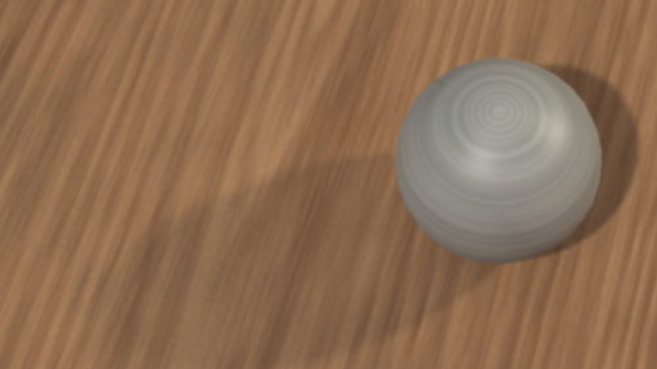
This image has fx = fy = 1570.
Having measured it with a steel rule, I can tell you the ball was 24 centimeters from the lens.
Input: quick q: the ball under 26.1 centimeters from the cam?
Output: yep
